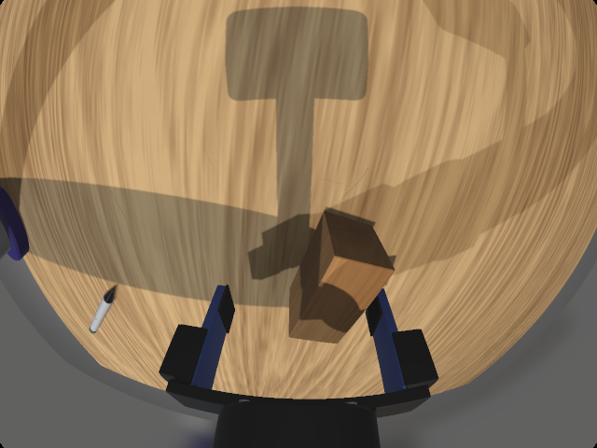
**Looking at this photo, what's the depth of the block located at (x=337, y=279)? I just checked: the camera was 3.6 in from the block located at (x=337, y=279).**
3.6 in

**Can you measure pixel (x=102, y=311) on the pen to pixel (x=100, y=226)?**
approximately 4.1 in

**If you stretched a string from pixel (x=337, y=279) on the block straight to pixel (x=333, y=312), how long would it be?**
approximately 0.9 in

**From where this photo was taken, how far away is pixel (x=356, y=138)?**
approximately 3.9 in

